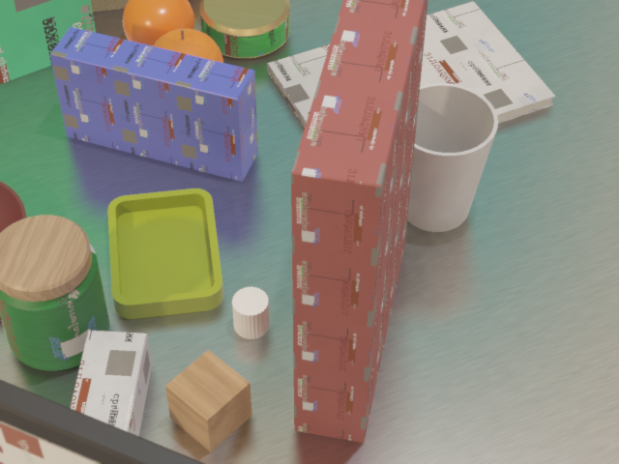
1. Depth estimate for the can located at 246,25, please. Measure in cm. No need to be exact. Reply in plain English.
Seen from the camera, the can located at 246,25 lies at a depth of 113 centimetres.
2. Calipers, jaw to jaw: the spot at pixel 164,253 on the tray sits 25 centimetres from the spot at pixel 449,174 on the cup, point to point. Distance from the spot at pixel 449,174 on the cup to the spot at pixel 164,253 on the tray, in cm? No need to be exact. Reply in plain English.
Between the spot at pixel 164,253 on the tray and the spot at pixel 449,174 on the cup, the distance is 25 centimetres.
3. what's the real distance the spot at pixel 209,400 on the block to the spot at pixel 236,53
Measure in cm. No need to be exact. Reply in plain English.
A string stretched from the spot at pixel 209,400 on the block to the spot at pixel 236,53 would measure 43 centimetres.
